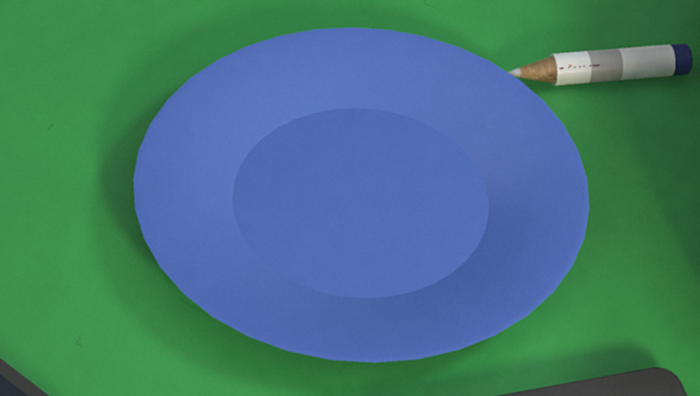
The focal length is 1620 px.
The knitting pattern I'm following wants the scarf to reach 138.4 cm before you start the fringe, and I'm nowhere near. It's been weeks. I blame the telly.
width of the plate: 21.4 cm
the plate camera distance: 77.8 cm
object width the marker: 1.6 cm
